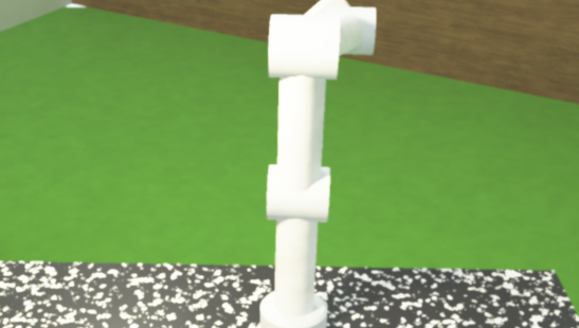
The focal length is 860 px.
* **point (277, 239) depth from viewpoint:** 41 inches
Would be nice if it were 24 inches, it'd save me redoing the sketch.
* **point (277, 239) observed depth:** 41 inches
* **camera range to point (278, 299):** 42 inches
